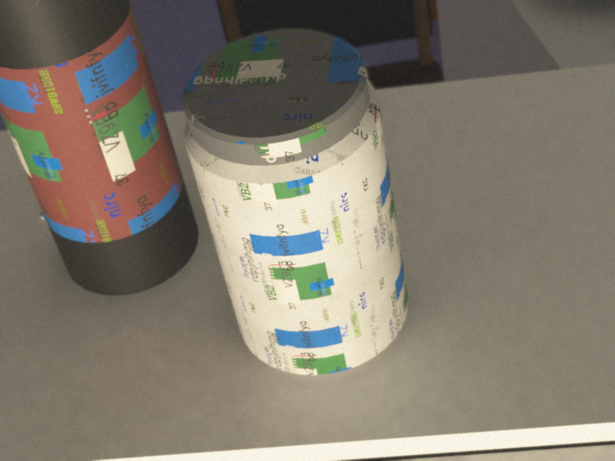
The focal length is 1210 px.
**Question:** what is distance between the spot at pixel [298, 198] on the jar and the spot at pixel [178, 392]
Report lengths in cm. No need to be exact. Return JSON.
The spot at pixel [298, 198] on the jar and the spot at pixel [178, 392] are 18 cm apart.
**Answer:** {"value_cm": 18}

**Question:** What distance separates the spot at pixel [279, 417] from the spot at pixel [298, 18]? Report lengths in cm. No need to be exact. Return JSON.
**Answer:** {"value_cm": 245}

